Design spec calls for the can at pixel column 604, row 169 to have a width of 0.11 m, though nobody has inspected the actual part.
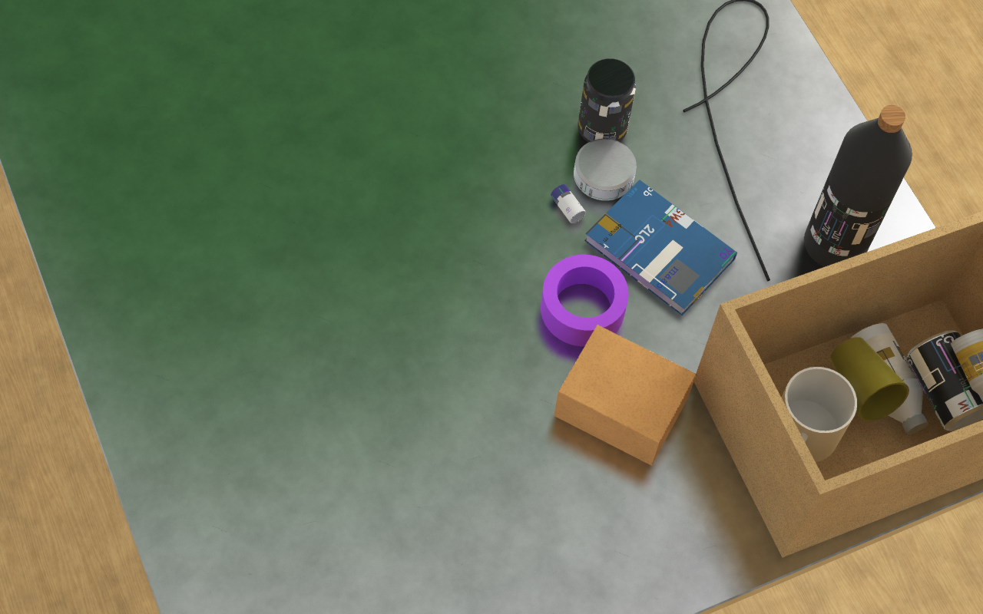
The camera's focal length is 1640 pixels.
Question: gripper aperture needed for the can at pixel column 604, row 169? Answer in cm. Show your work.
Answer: Depth: about 225.6 cm
Opposite edges: (575, 163), (634, 175)
Span in the image = sqrt((634 - 575)^2 + (175 - 163)^2) = 60 px
Physical span = depth * span in the image / focal length = 225.6 * 60 / 1640 = 8.3 cm
